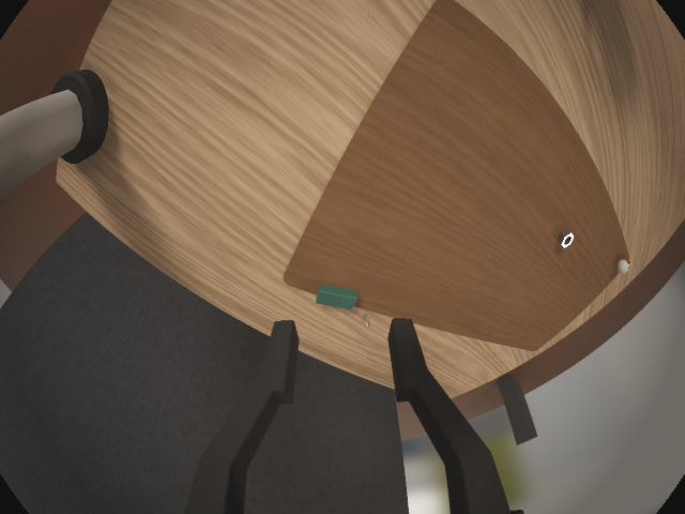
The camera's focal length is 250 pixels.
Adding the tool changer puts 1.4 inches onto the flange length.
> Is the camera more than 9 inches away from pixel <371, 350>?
Yes
